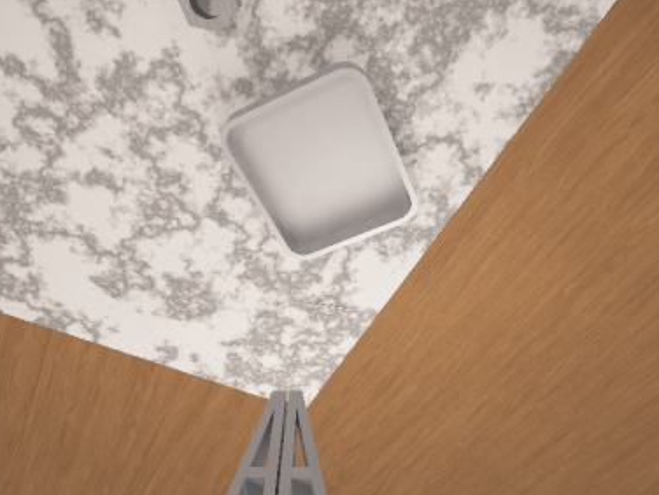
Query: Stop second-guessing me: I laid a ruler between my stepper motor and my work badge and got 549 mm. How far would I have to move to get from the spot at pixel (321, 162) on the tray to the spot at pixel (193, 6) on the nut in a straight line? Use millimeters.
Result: I'd say 156 mm.
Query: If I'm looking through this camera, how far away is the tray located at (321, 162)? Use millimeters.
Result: The depth is 398 mm.
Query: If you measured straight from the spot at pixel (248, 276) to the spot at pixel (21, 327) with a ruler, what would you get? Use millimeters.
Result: Close to 1747 mm.
